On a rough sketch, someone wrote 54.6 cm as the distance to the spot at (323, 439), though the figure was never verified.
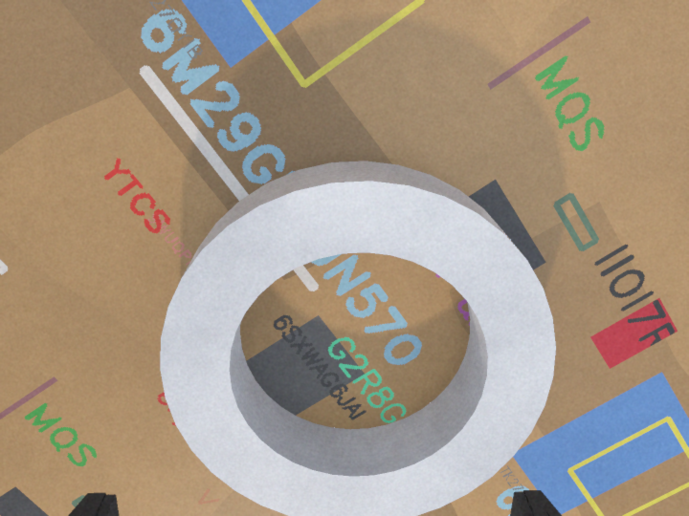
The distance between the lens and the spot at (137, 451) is 21.9 cm.
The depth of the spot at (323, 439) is 21 cm.
